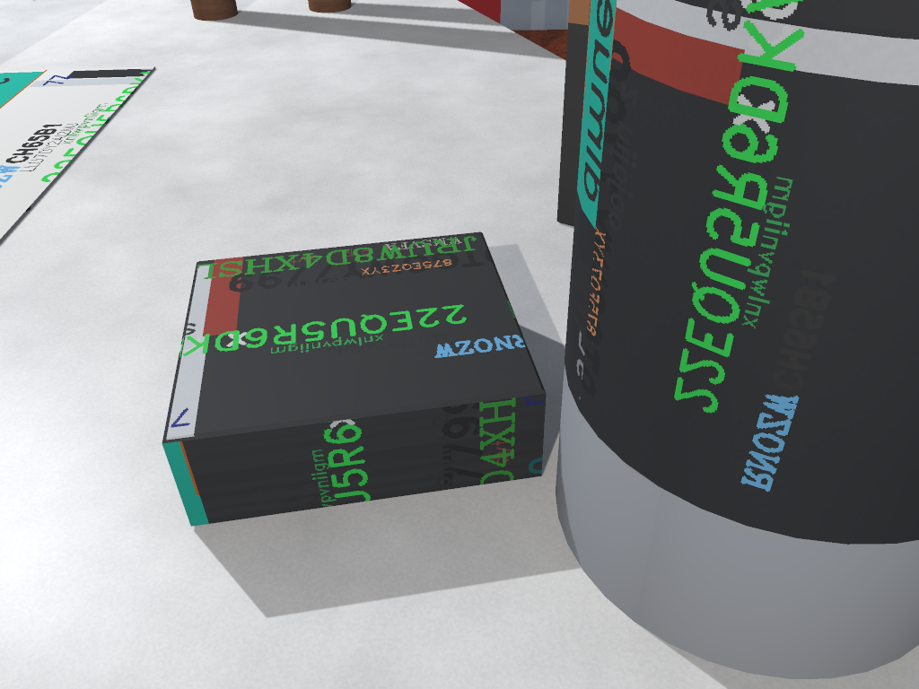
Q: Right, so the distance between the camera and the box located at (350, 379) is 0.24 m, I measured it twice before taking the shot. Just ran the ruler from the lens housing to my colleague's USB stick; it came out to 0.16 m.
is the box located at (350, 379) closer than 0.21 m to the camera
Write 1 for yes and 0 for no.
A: 0
